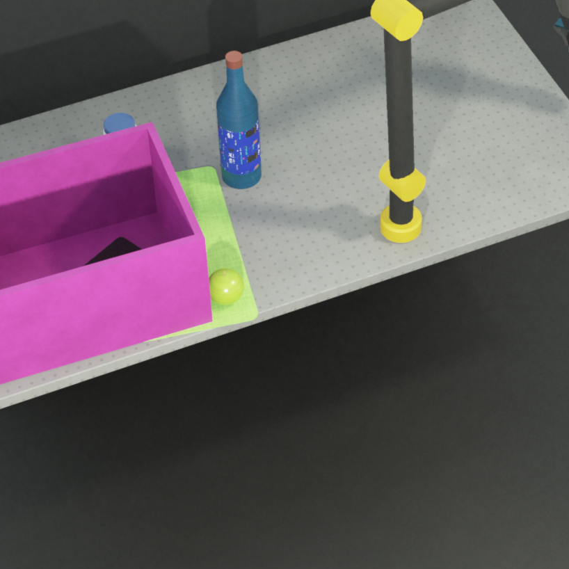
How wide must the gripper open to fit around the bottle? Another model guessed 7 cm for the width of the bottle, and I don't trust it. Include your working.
Depth ≈ 320.4 cm
Opposite edges: (217, 121), (258, 118)
Apparent size = sqrt((258 - 217)^2 + (121 - 118)^2) = 41 px
Focal length ≈ 1750 px
True size = depth * apparent size / focal length = 320.4 * 41 / 1750 = 7.5 cm
